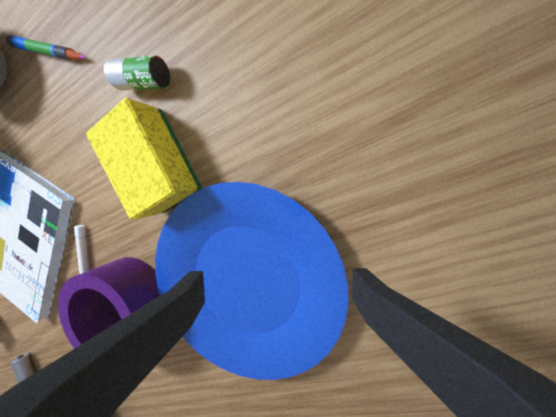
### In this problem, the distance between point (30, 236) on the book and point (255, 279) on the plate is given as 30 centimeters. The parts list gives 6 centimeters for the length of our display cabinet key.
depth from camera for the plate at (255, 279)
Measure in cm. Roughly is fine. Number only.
22

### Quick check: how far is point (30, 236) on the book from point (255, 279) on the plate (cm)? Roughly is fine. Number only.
30

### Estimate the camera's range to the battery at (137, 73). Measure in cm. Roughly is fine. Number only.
20

